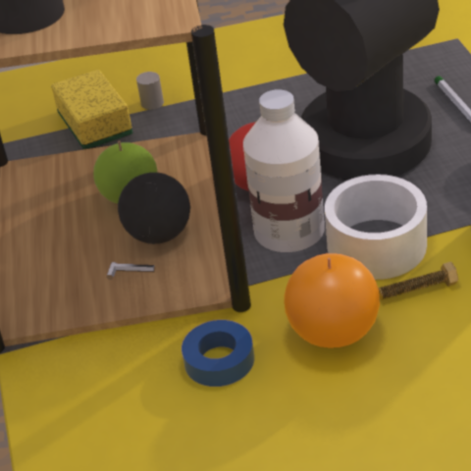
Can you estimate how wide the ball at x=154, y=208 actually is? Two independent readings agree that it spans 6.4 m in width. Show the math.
6.4 m can't be right, so I'll go by the picture.
Depth ~ 106.5 cm
Opposite edges: (118, 208), (189, 208)
Size in pixels = 189 - 118 = 71 px
Focal length ~ 1170 px
True size = depth * size in pixels / focal length = 106.5 * 71 / 1170 = 6.5 cm
